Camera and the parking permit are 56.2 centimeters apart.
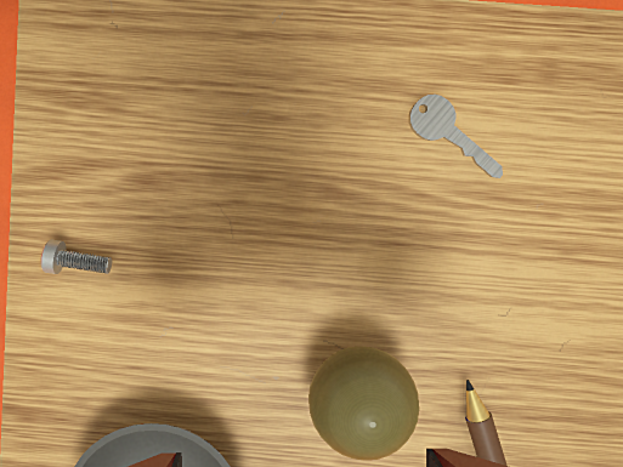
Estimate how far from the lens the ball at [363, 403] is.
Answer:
21.9 centimeters
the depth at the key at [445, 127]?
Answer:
25.4 centimeters
